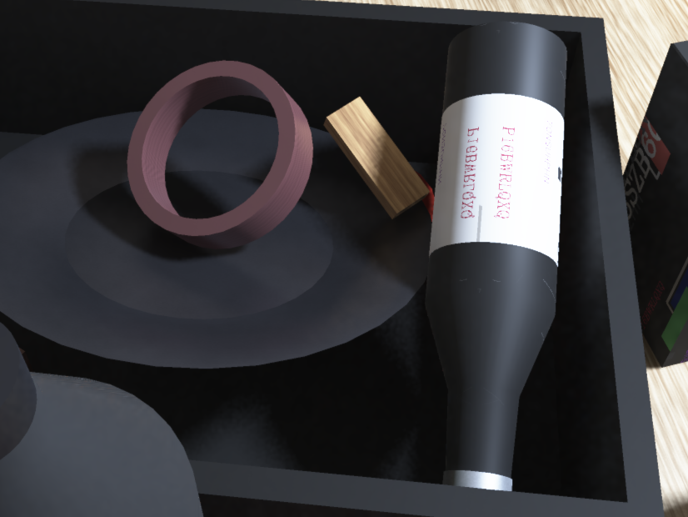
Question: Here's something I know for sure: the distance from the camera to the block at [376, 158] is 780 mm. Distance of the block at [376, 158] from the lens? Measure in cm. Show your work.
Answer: Distance ≈ 78.0 cm (your figure)
So the depth is 78.0 cm.
